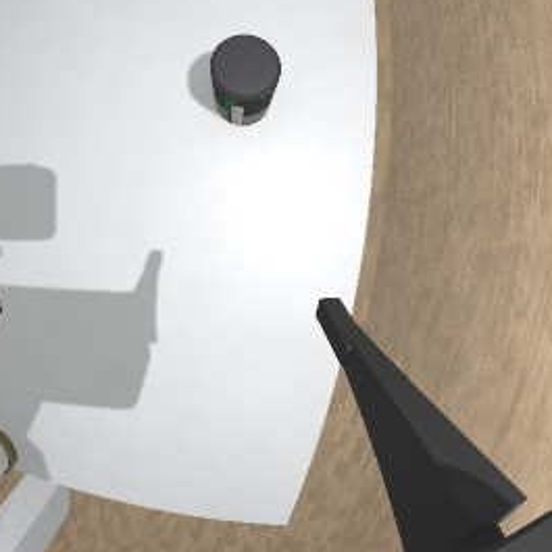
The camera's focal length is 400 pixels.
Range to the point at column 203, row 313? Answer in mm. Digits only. 475
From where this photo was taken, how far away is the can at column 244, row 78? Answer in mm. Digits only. 320
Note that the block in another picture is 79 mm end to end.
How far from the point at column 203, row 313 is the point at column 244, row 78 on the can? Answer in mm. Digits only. 277
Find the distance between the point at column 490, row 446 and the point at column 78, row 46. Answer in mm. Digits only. 896
